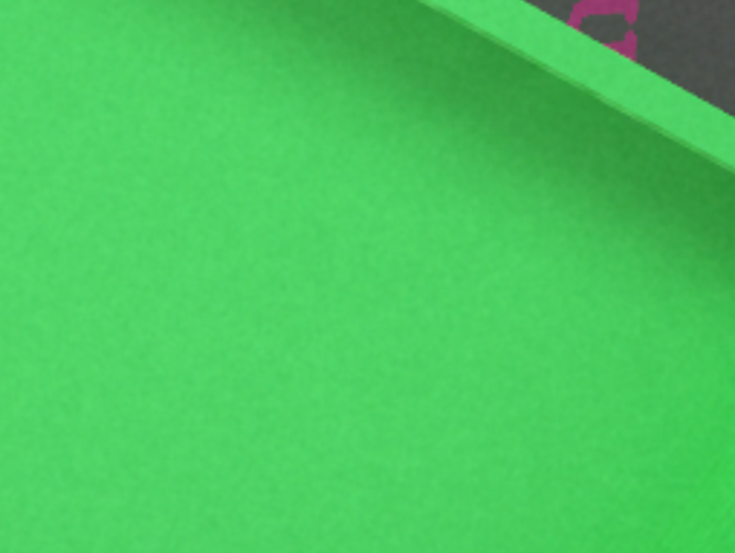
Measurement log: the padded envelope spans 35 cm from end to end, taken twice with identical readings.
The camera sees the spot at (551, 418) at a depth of 13 cm.
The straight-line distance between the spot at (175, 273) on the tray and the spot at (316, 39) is 4 cm.
